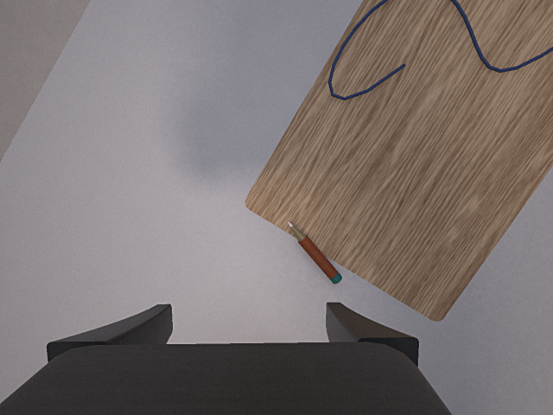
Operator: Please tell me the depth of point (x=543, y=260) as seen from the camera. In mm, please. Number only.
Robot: 347
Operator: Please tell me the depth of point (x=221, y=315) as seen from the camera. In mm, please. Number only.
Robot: 369
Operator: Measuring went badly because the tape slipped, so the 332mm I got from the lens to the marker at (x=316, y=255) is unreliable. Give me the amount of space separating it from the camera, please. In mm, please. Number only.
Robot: 343
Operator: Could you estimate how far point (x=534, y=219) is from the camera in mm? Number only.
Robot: 342
